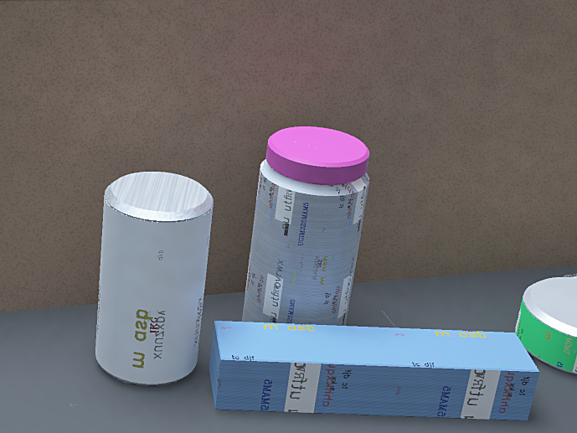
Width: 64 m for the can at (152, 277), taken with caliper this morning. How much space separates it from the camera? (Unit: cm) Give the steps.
64 m can't be right, so I'll go by the picture.
Actual size ≈ 6.4 cm
Endpoints: (100, 276), (204, 282)
Size in pixels = √((204 - 100)² + (282 - 276)²) = 104 px
Focal length ≈ 1140 px
Depth = focal length · actual size / size in pixels = 1140 · 6.4 / 104 = 70.2 cm
